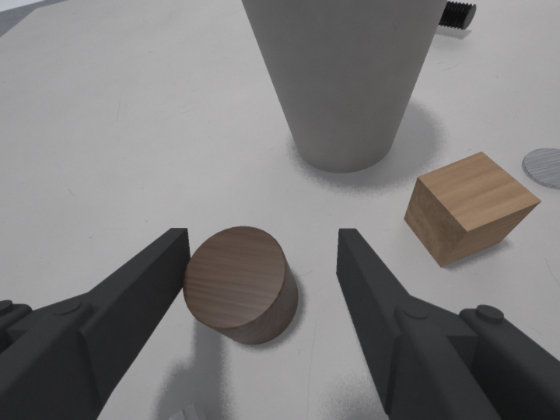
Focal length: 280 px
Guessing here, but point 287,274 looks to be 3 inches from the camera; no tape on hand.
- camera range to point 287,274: 3.9 inches
